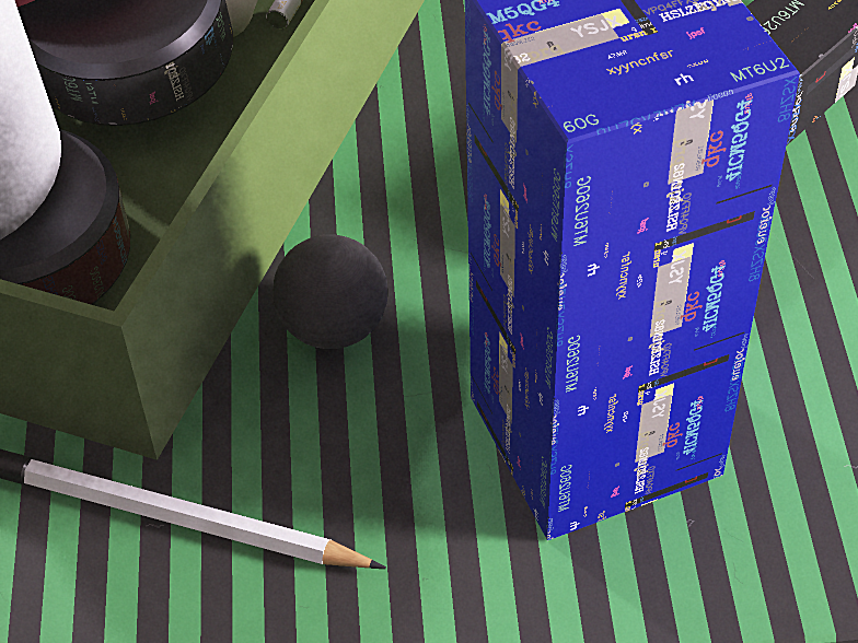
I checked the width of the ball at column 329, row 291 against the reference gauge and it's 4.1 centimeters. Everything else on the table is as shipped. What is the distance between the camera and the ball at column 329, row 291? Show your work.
Physical span = 4.1 cm (given)
Edge pixels: (273, 291), (386, 291)
Apparent span = 386 - 273 = 113 px
Focal length ≈ 1680 px
Depth = focal length · physical span / apparent span = 1680 · 4.1 / 113 = 61.0 cm
